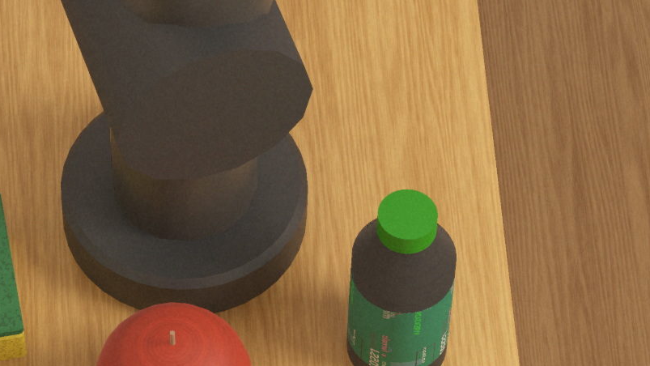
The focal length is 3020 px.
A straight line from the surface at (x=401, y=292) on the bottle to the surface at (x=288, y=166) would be 14 cm long.
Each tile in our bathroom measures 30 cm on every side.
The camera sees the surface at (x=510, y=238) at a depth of 239 cm.
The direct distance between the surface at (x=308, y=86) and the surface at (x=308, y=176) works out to 18 cm.
